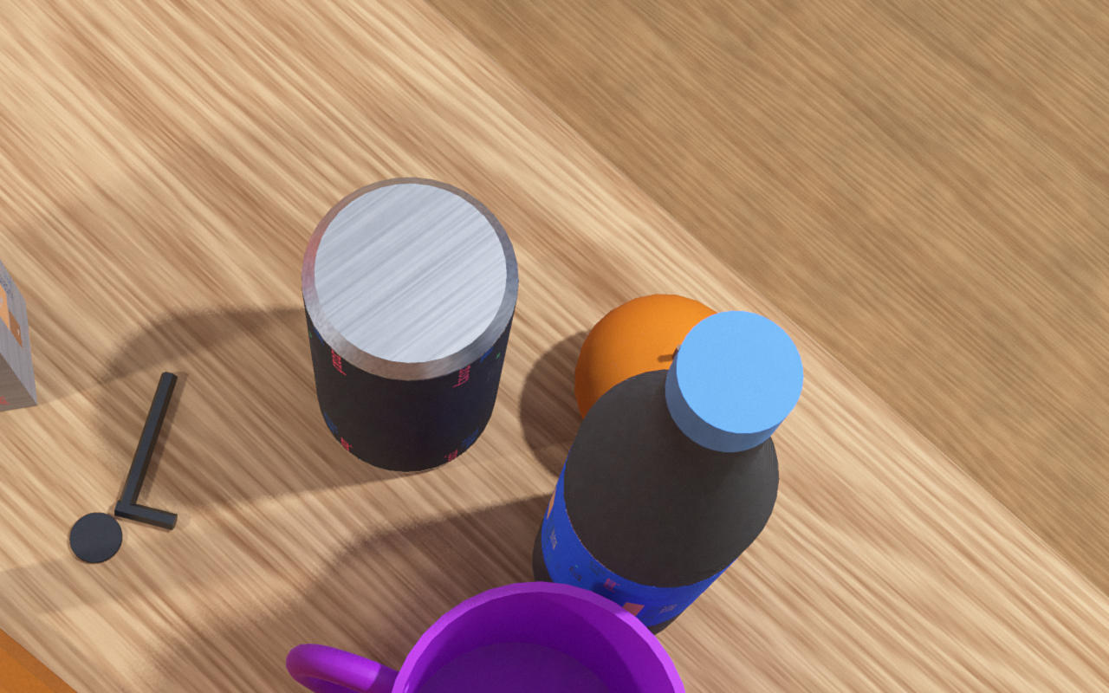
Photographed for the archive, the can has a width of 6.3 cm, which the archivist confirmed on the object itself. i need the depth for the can 50 cm
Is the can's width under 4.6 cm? no
